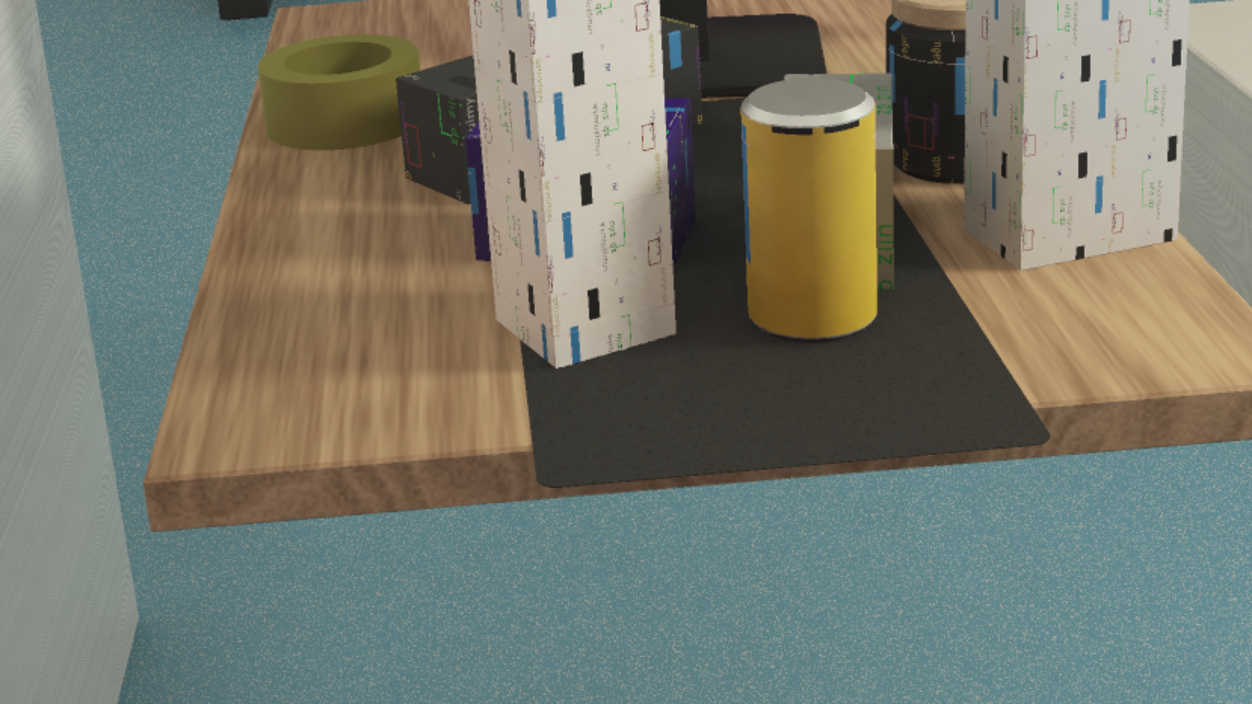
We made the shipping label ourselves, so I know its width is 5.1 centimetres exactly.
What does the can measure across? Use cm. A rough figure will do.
6 centimetres
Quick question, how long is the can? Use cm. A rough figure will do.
13 centimetres
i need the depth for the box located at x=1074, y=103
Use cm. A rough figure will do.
101 centimetres
